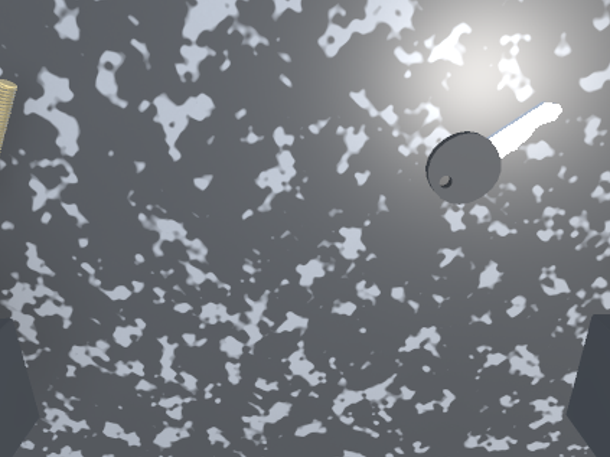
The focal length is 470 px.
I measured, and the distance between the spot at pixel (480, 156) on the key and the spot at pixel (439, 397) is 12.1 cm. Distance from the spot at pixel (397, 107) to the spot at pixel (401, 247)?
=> About 5.8 cm.
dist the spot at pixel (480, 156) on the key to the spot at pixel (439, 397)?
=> 12.1 cm.
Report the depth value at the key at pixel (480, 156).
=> About 18.2 cm.
